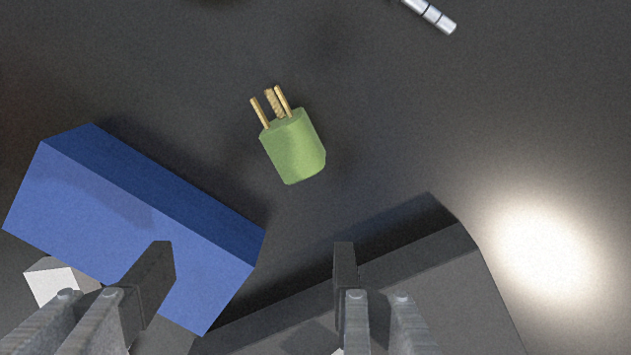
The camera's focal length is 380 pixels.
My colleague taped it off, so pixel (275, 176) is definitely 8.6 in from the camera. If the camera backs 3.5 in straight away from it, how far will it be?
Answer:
Going by the figure you gave, it's 12.1 in.
